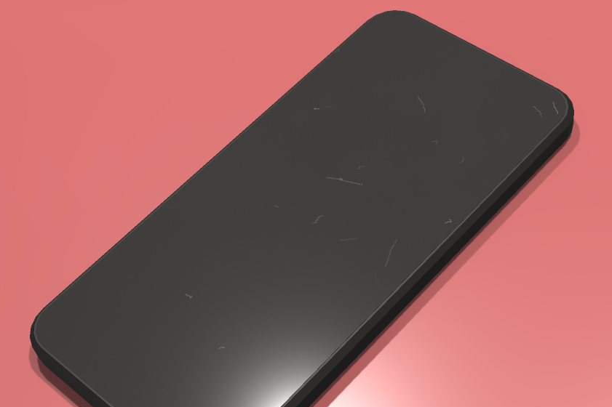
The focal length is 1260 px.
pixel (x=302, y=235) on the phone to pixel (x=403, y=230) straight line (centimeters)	2.5
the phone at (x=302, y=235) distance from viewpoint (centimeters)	31.7
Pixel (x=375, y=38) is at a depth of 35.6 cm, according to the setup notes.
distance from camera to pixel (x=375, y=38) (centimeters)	35.6
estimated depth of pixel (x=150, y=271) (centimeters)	31.7
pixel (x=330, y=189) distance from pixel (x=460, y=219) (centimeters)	3.5
